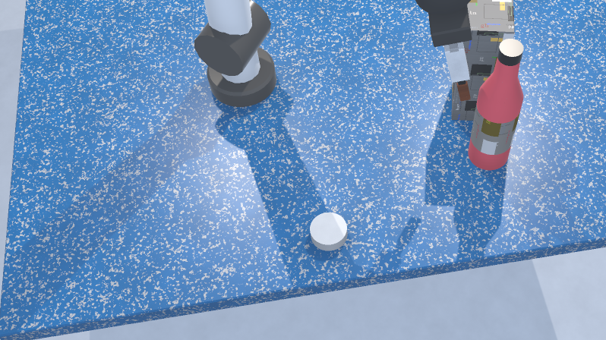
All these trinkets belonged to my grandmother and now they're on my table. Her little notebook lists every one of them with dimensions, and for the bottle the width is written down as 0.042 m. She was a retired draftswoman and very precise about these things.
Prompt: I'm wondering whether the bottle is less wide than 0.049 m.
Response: Yes

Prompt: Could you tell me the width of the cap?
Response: 0.036 m

